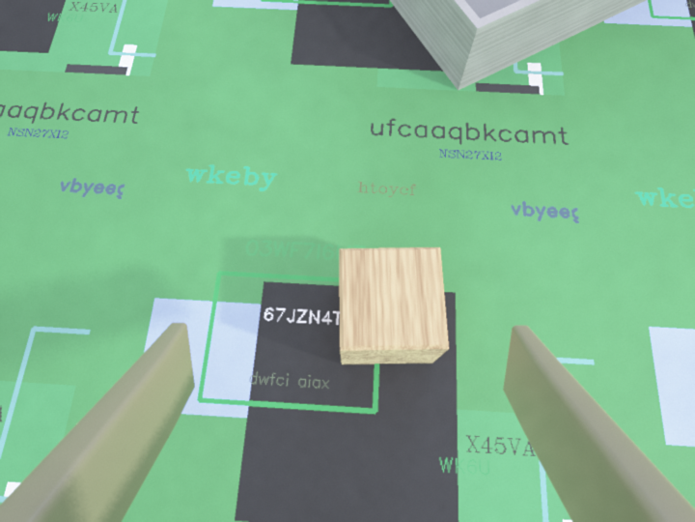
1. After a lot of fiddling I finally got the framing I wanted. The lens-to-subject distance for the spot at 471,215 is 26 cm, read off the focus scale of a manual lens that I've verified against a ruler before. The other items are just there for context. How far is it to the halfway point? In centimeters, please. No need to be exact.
13 cm.
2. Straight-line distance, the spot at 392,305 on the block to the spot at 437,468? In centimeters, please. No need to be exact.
8 cm.
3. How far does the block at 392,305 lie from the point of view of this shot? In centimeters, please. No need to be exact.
20 cm.
